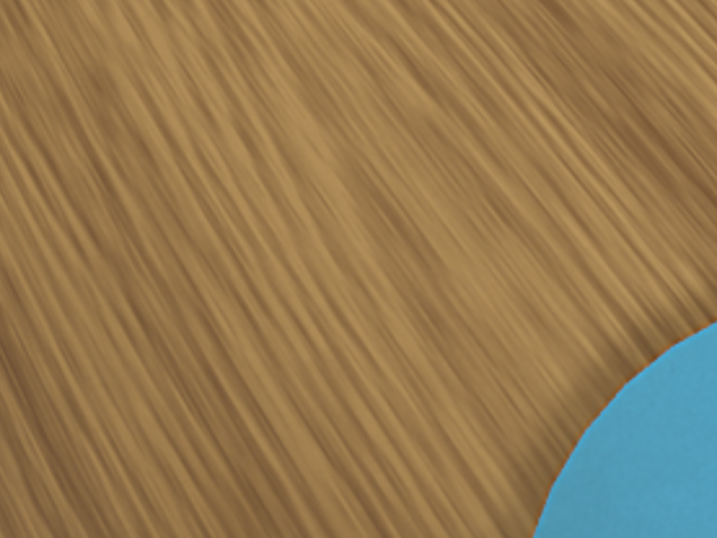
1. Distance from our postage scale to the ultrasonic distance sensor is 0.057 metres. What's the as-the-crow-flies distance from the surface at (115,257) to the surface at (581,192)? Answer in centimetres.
6.4
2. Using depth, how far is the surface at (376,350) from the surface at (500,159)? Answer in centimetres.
3.2
